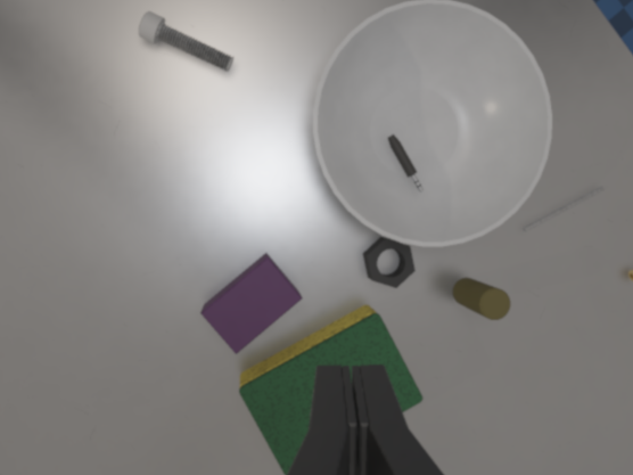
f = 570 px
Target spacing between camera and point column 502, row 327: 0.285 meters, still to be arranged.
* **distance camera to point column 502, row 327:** 0.44 meters
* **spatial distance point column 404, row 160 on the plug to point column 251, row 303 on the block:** 0.148 meters
